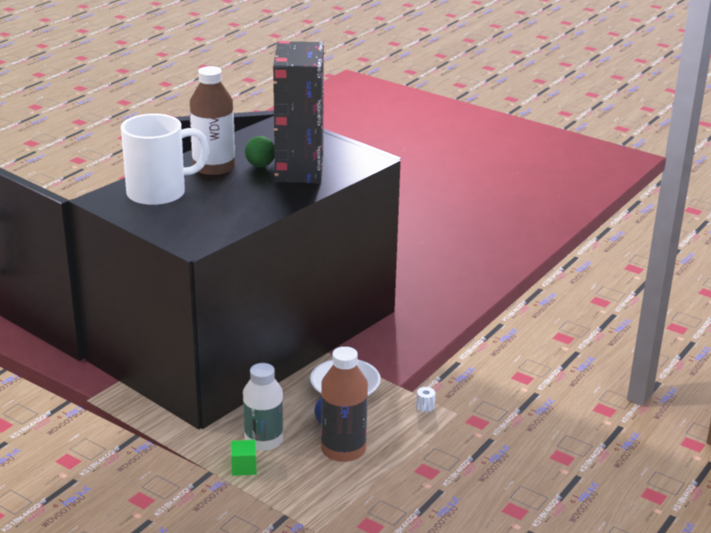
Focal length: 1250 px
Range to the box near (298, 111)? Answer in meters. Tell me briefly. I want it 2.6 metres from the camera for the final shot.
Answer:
Around 1.64 metres.
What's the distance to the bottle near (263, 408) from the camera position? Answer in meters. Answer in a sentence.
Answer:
It's 1.57 metres away.
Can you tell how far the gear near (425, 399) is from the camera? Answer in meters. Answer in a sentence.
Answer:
It's about 1.67 metres away.
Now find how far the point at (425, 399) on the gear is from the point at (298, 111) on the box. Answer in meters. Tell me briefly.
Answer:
Around 0.42 metres.
